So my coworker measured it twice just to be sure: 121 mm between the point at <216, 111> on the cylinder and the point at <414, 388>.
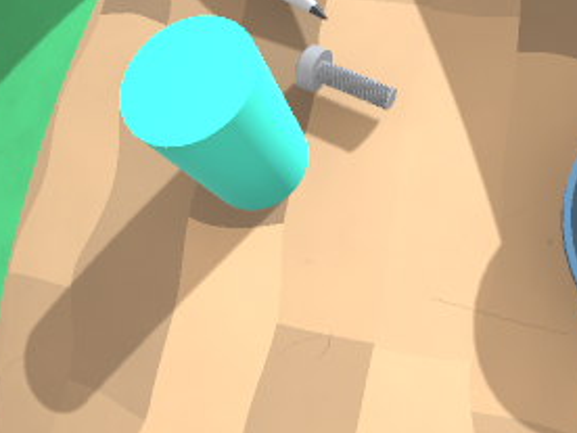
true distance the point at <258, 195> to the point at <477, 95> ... 102 mm
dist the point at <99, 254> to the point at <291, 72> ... 122 mm
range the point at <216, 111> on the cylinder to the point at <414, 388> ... 121 mm
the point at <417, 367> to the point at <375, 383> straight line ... 17 mm
